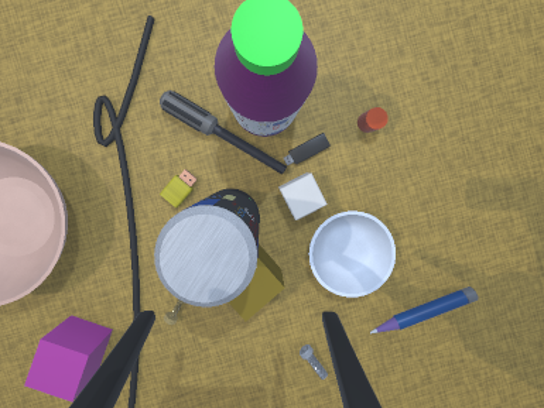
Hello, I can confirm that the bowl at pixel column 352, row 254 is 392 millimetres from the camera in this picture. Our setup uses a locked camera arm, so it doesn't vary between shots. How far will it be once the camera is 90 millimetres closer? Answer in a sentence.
That comes to 302 millimetres.
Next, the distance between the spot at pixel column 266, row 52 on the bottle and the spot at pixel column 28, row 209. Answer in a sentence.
I get 366 millimetres.
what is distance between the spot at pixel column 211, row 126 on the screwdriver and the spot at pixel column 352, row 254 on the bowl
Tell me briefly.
228 millimetres
